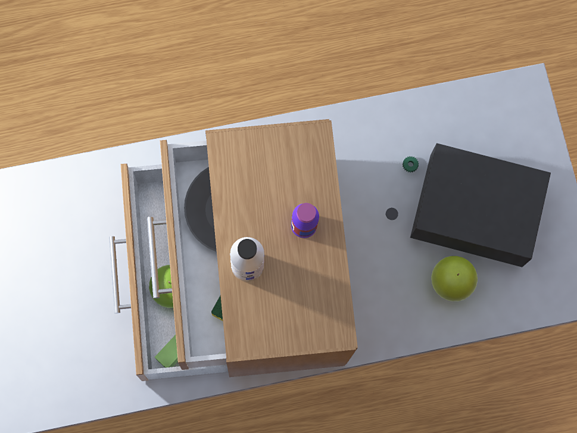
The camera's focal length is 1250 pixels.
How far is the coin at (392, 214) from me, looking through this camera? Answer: Approximately 2.37 meters.
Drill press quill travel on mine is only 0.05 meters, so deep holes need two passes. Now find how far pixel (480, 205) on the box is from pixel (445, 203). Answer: Approximately 0.07 meters.
